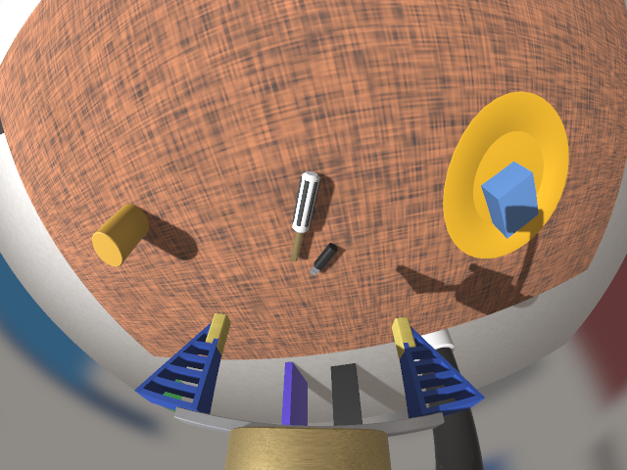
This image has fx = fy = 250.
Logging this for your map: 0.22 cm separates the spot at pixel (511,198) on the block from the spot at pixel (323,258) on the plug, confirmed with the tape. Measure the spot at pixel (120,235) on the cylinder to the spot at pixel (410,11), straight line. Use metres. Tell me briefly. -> Just about 0.359 metres.
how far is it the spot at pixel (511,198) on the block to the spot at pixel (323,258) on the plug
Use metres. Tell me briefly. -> 0.22 cm can't be right. It looks like about 0.224 metres.
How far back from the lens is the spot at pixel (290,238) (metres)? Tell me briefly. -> It's 0.274 metres away.
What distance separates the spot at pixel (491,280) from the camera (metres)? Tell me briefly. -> Somewhere near 0.325 metres.
